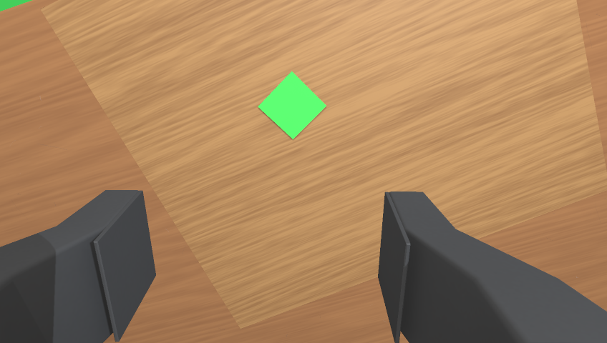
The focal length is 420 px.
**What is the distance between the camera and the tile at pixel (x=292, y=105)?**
Approximately 387 mm

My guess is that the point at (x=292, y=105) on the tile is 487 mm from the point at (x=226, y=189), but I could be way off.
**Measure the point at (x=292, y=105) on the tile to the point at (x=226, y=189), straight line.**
Approximately 109 mm

